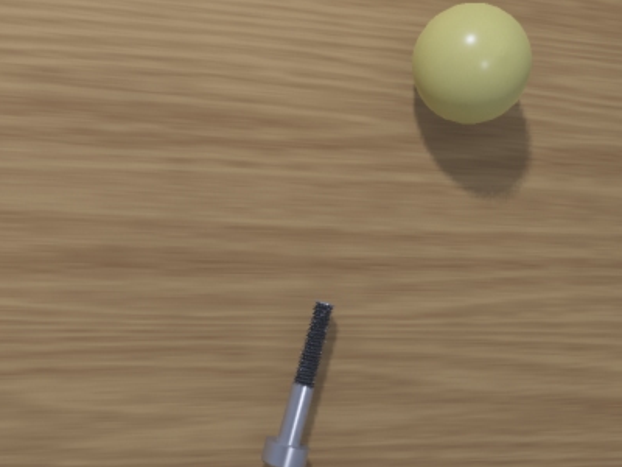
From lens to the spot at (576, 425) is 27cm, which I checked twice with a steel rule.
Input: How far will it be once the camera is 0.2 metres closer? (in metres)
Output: 0.07
